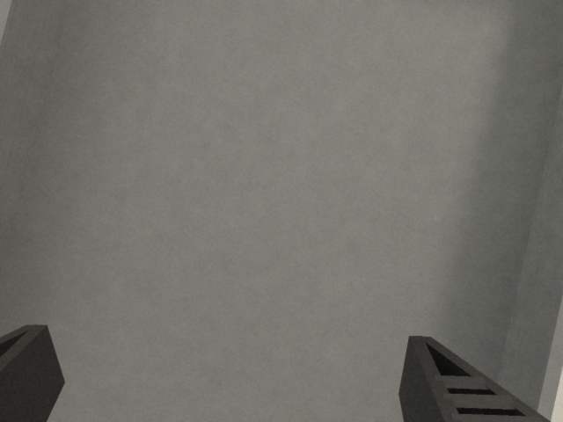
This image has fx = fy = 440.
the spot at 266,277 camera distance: 17.2 centimetres
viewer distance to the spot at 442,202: 16.8 centimetres
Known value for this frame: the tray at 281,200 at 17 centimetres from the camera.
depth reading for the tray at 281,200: 17 centimetres
